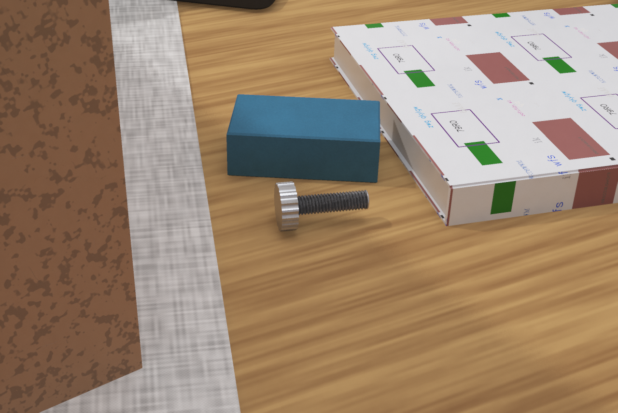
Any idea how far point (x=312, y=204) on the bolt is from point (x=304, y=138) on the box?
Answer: Around 0.038 m
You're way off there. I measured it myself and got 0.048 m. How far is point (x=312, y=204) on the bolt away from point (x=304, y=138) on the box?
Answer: 0.048 m
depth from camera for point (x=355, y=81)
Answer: Around 0.606 m
